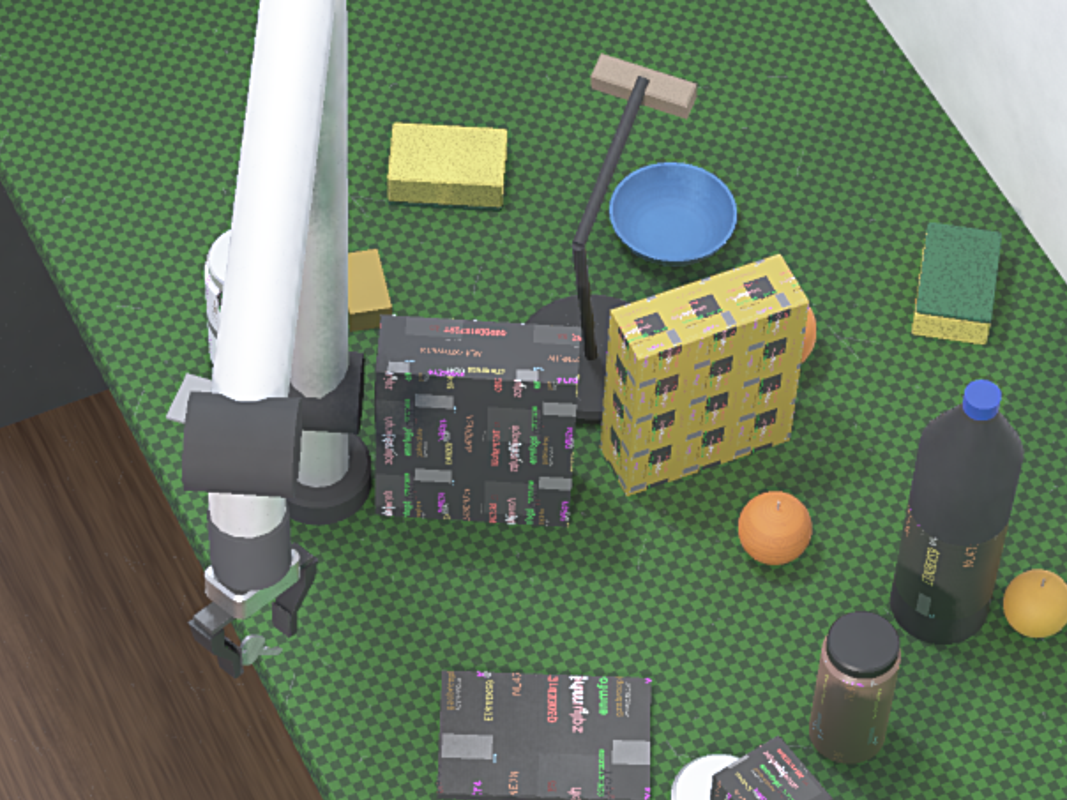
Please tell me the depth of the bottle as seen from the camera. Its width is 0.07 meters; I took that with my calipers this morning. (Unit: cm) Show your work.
Physical size ≈ 7.0 cm (your figure)
Edges: (908, 500), (1008, 523)
Size in the image = √((1008 - 908)² + (523 - 500)²) = 103 px
Focal length ≈ 3920 px
Depth = focal length × physical size / size in the image = 3920 × 7.0 / 103 = 266.4 cm
